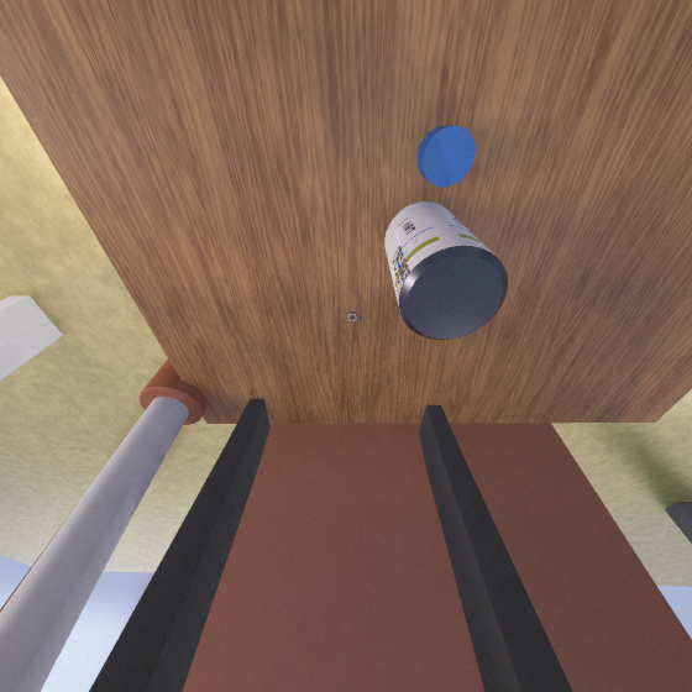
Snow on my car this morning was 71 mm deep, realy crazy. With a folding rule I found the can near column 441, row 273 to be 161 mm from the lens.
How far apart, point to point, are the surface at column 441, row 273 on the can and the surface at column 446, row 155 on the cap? 110 mm
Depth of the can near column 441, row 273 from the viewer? 161 mm
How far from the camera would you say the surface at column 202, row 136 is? 223 mm
